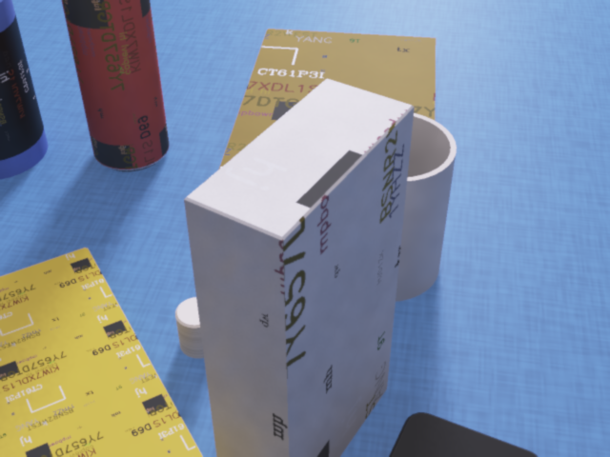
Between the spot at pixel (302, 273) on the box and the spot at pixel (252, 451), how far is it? 10.6 cm
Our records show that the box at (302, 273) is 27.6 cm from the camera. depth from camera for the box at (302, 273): 27.6 cm
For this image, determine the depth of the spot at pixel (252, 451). 34.4 cm
